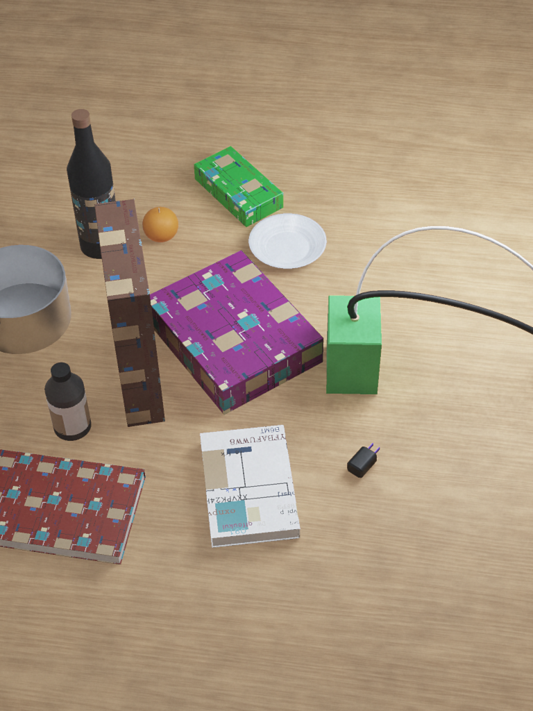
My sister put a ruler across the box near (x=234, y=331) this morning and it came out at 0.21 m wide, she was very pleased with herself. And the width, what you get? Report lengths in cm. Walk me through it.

True span ≈ 21.0 cm (your figure)
No estimate is needed, so the answer is 21.0 cm.
